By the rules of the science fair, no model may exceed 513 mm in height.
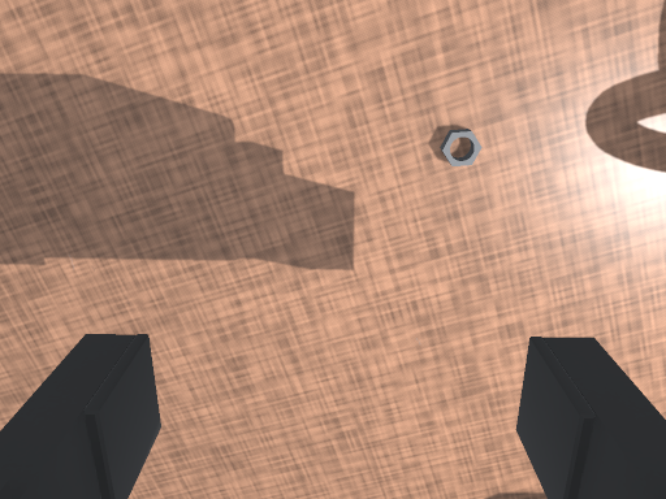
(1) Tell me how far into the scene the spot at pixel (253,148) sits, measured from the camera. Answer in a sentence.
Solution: Relative to the camera, the spot at pixel (253,148) sits at a depth of 160 mm.
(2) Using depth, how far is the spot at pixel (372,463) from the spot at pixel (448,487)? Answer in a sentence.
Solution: Measured in 3D, the distance from the spot at pixel (372,463) to the spot at pixel (448,487) is 31 mm.
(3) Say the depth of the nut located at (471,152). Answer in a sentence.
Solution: The camera sees the nut located at (471,152) at a depth of 155 mm.
